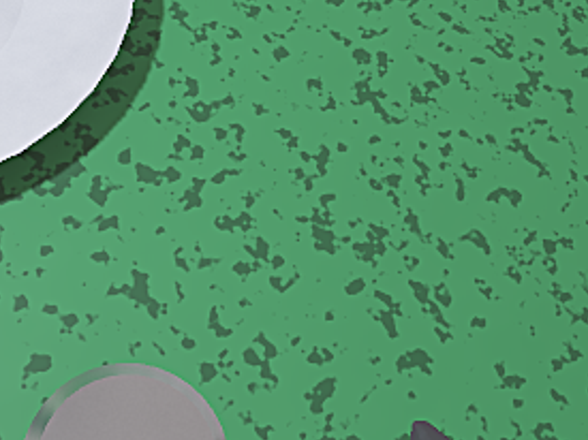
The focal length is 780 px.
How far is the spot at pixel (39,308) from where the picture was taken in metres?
0.327
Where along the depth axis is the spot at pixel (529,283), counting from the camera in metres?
0.401
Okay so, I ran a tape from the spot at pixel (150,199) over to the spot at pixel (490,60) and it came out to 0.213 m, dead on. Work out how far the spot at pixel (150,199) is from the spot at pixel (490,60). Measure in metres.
0.213
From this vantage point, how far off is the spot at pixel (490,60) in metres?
0.454
